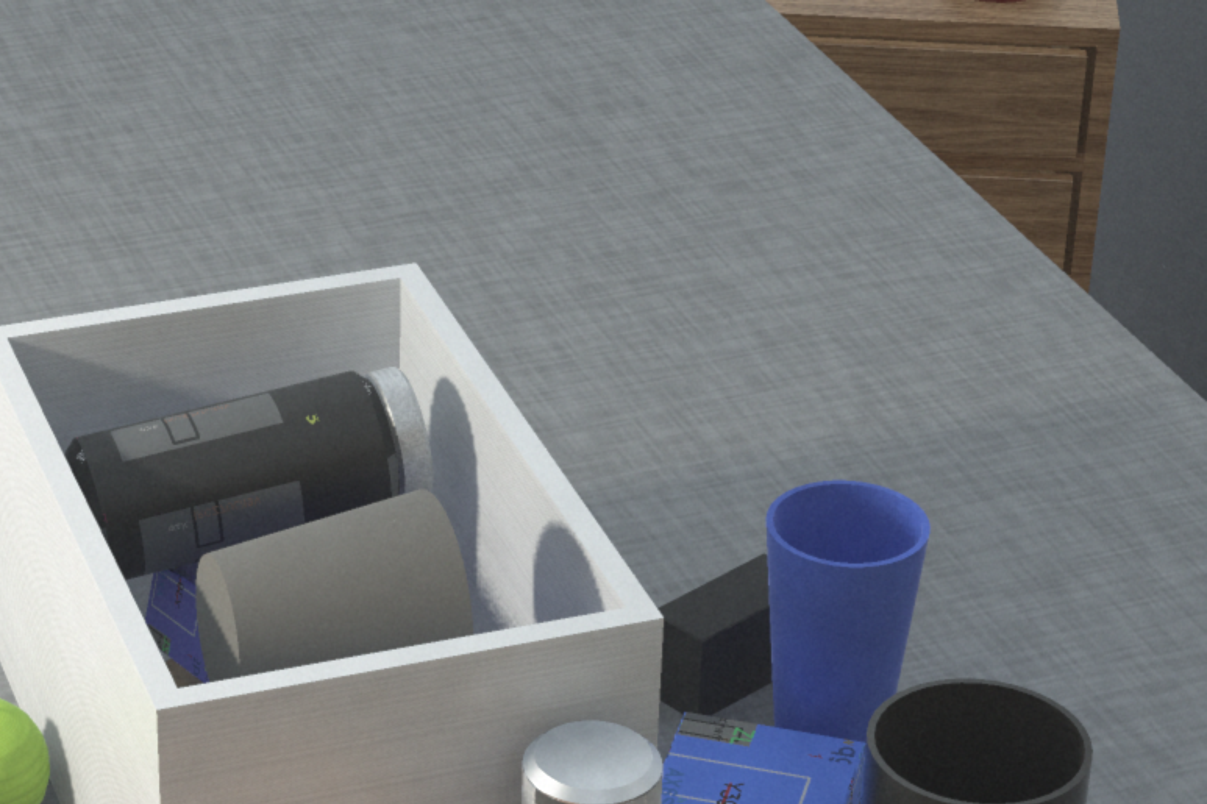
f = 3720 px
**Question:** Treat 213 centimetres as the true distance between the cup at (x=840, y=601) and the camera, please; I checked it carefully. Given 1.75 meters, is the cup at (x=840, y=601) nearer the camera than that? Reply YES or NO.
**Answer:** NO

